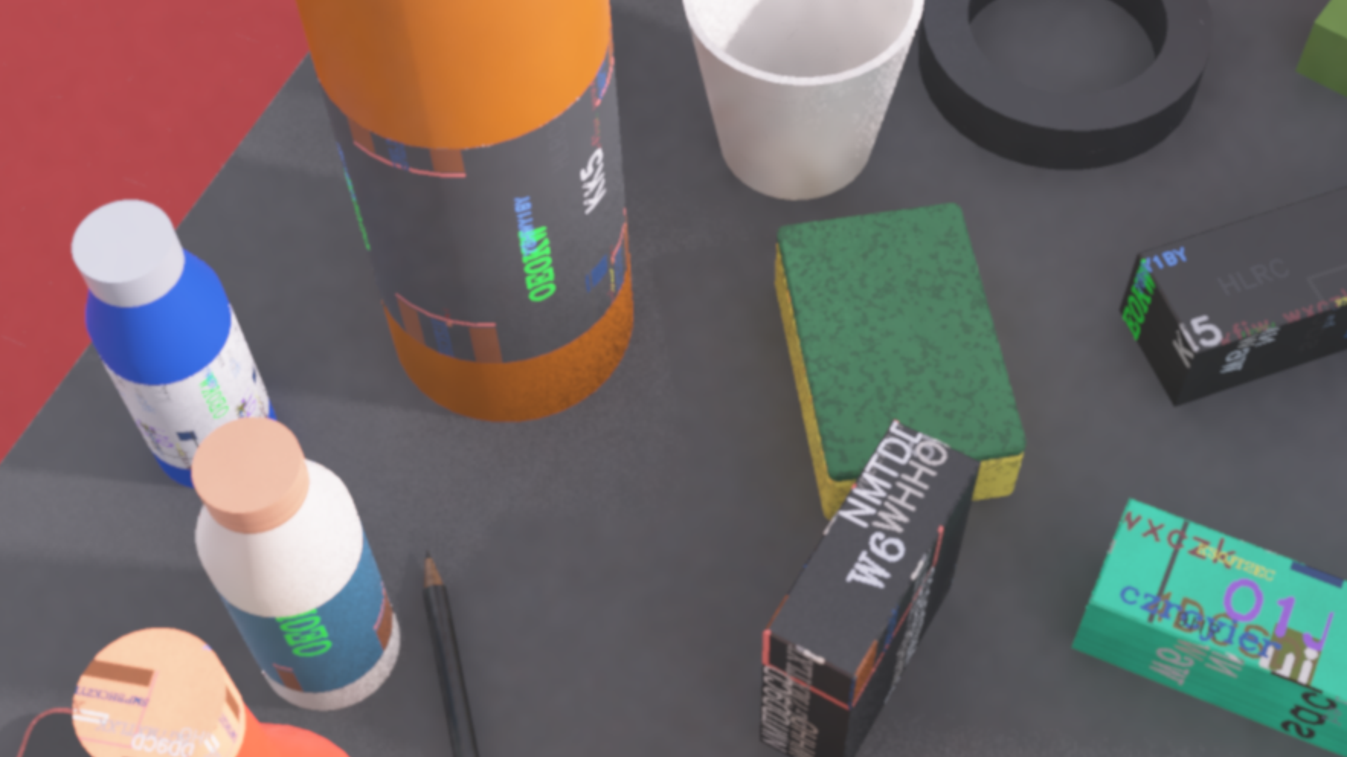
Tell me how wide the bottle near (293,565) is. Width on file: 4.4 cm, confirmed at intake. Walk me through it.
Actual size = 4.4 cm (given)
There's nothing to calculate: the width is 4.4 cm.
